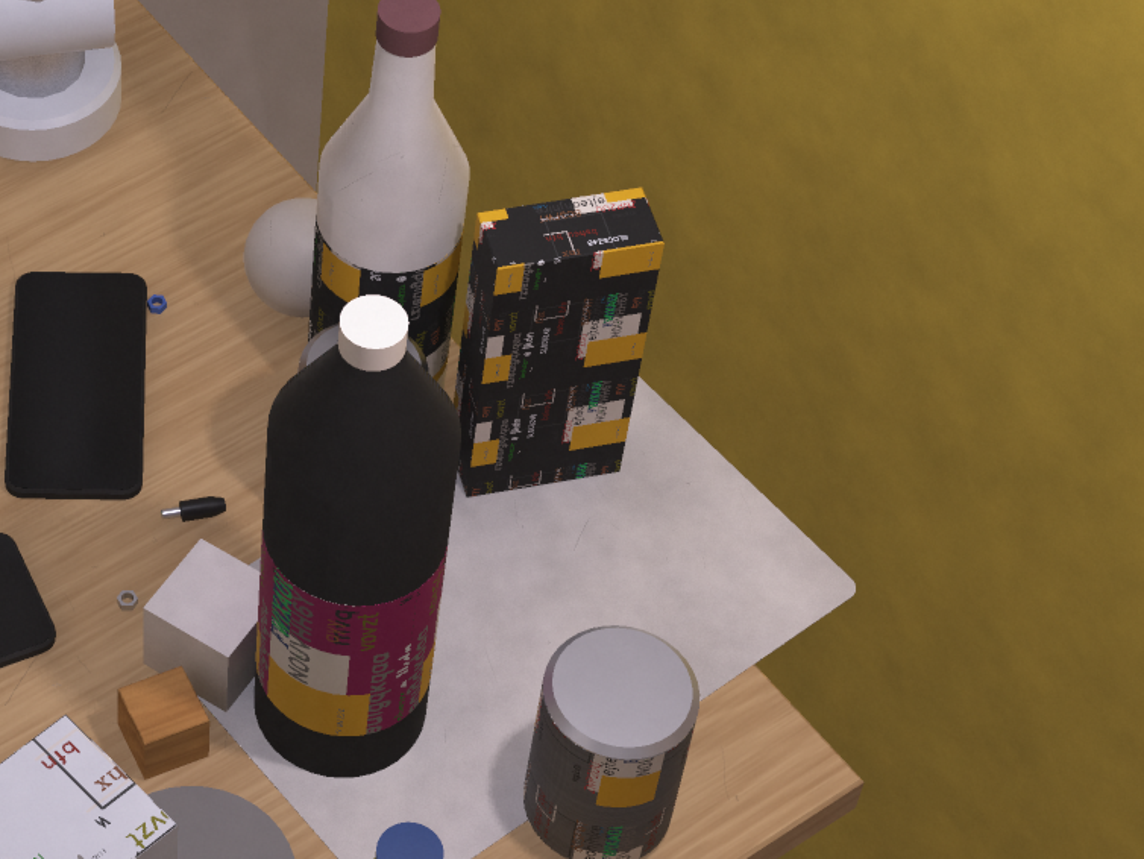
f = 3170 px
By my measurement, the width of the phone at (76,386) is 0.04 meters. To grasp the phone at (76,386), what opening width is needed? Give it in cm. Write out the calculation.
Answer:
Physical size ≈ 4.0 cm (from the question)
Answer: 4.0 cm
